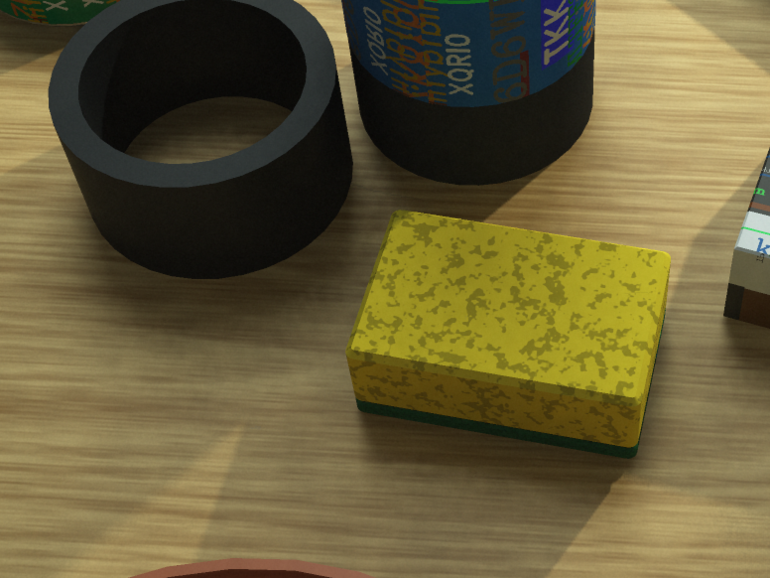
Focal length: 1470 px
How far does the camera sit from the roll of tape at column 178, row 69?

0.536m

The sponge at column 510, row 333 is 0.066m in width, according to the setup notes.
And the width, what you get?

0.066m

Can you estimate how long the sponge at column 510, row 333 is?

0.093m

